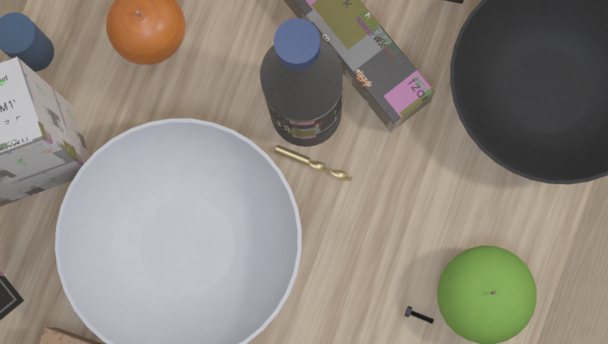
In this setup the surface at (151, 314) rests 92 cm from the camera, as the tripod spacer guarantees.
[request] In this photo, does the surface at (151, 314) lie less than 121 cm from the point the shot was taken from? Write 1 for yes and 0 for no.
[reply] 1
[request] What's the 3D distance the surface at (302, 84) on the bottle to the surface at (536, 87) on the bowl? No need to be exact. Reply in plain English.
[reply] 26 cm
